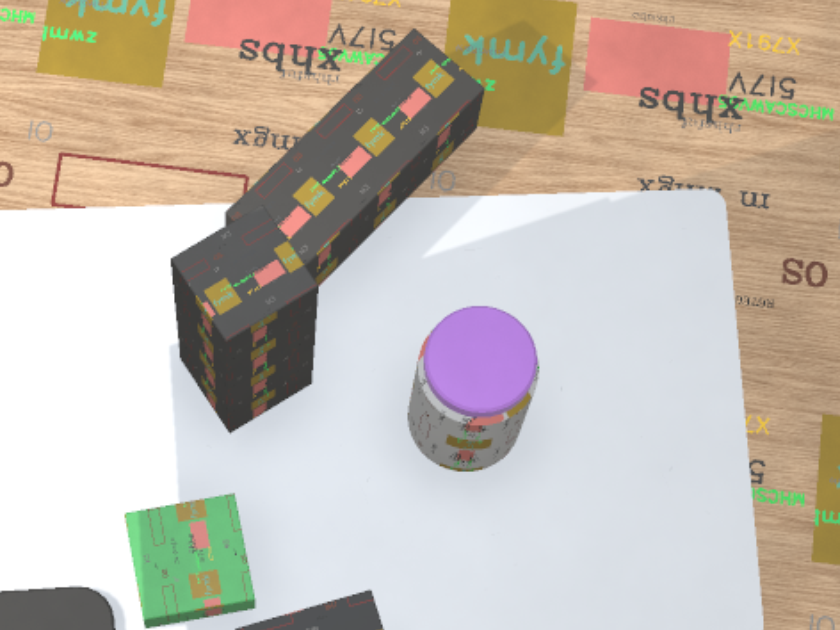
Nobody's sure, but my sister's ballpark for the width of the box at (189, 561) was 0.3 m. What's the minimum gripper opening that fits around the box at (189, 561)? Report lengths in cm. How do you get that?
Depth ≈ 162.2 cm
Opposite edges: (136, 570), (244, 551)
Apparent size = √((244 − 136)² + (570 − 551)²) = 110 px
Focal length ≈ 2320 px
Actual size = depth × apparent size ÷ focal length = 162.2 × 110 ÷ 2320 = 7.7 cm
